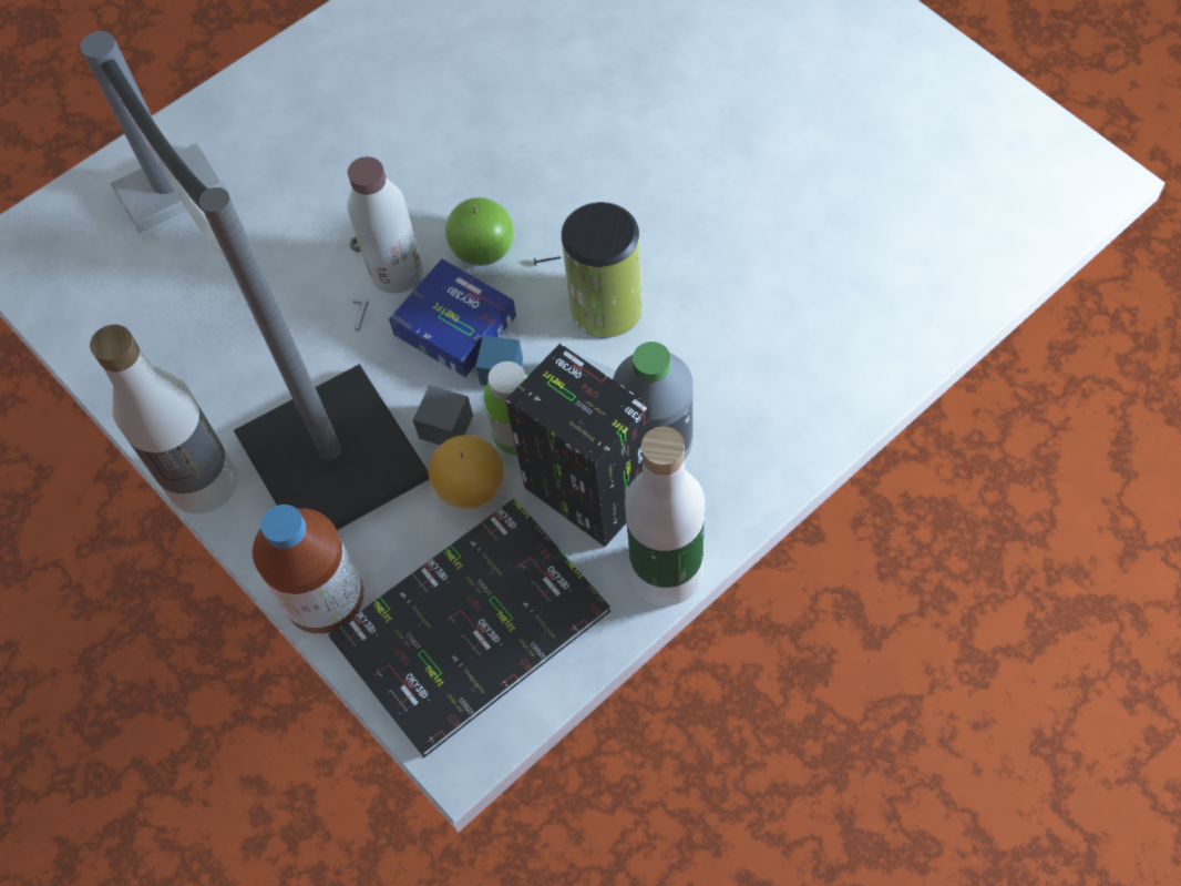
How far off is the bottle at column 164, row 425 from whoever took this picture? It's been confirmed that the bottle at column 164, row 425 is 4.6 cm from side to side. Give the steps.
Physical span = 4.6 cm (from the question)
Edges: (126, 440), (192, 396)
Span in the image = sqrt((192 - 126)^2 + (440 - 396)^2) = 79 px
Focal length ≈ 1510 px
Depth = focal length * physical span / span in the image = 1510 * 4.6 / 79 = 87.9 cm
